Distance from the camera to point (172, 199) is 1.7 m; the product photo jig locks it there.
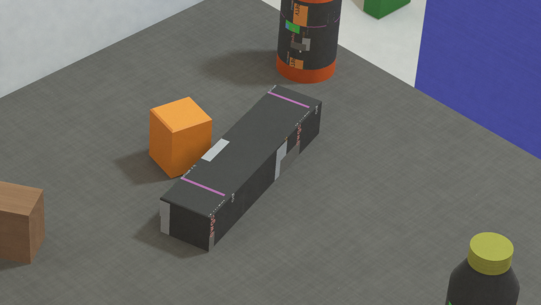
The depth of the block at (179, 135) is 1.8 m.
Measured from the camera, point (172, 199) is 1.7 m away.
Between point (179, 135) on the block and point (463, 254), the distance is 0.3 m.
